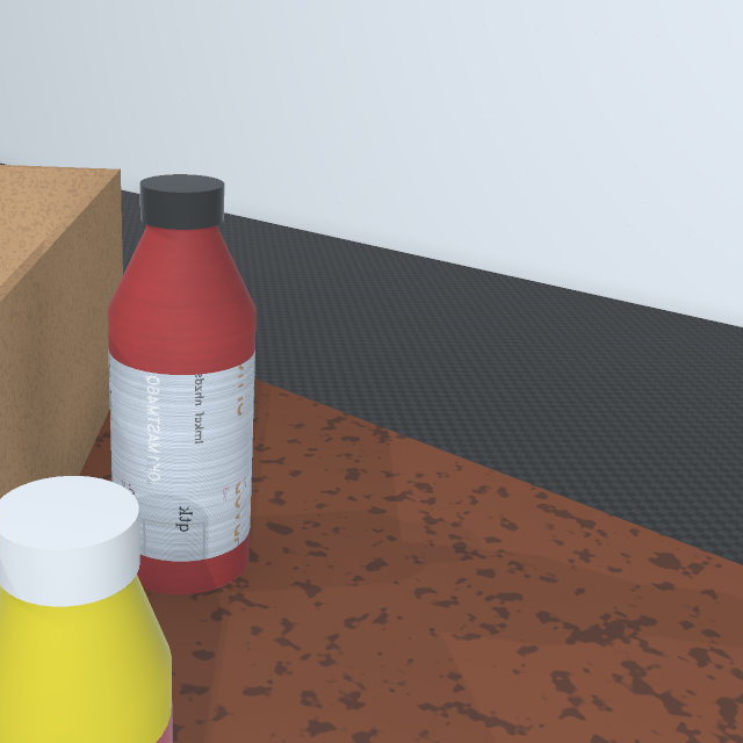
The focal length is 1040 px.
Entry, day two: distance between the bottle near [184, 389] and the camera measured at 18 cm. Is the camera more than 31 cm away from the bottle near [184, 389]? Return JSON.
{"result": false}
